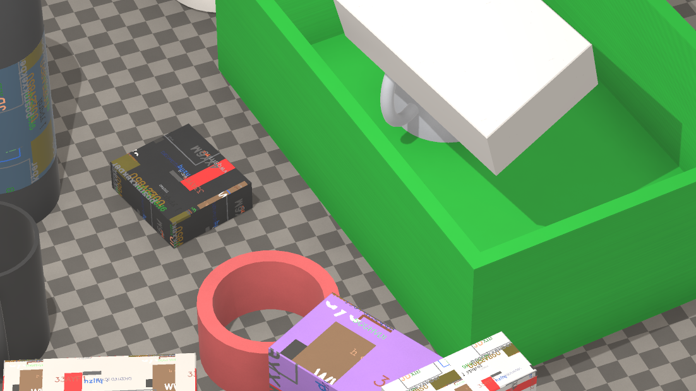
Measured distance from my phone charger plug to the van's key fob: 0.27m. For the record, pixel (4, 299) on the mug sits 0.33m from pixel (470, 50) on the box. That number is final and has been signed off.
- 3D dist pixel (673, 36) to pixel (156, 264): 0.37m
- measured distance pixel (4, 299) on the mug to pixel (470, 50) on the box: 0.33m
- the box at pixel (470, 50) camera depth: 1.7m
